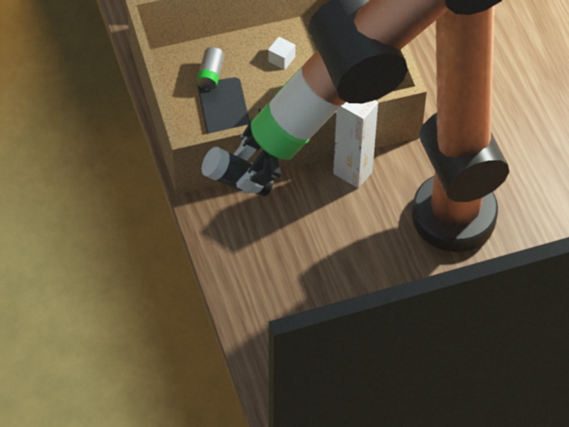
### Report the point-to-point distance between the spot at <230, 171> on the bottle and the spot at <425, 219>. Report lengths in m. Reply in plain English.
~0.41 meters

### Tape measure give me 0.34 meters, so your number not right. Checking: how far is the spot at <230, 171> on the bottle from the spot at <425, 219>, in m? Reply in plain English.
0.34 meters, going by the figure you gave.

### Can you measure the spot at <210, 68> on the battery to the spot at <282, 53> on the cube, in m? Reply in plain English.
0.1 meters

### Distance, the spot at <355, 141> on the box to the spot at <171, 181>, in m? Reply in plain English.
Straight line: 0.25 meters.

